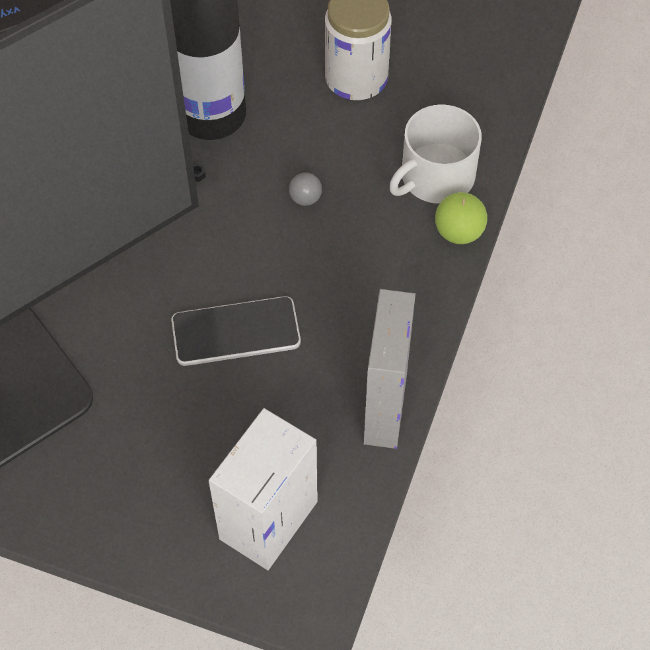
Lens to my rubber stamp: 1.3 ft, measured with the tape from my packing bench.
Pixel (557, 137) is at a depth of 8.9 ft.
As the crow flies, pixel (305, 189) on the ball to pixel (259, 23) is 1 ft.
